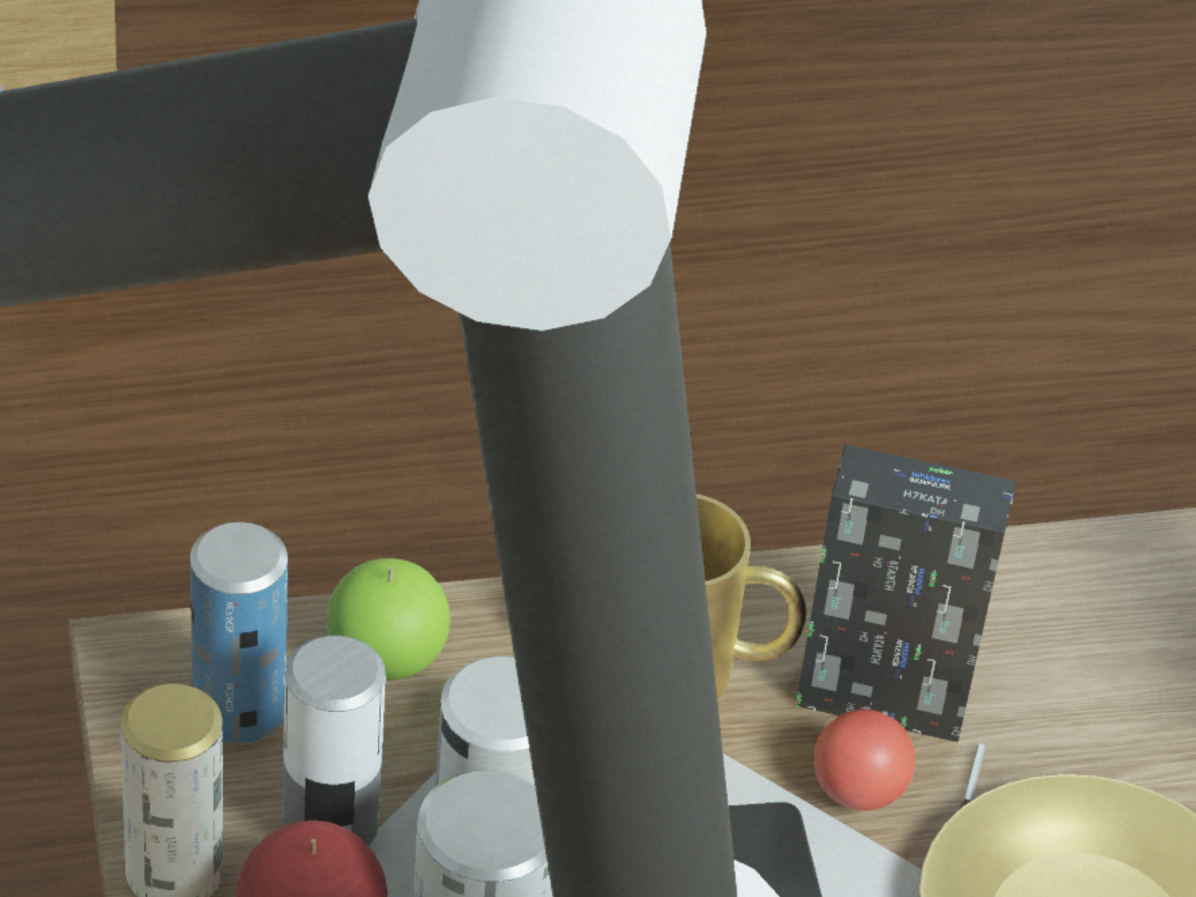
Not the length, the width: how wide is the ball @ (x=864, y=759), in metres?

0.05 meters

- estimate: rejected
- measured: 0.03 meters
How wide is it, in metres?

0.03 meters

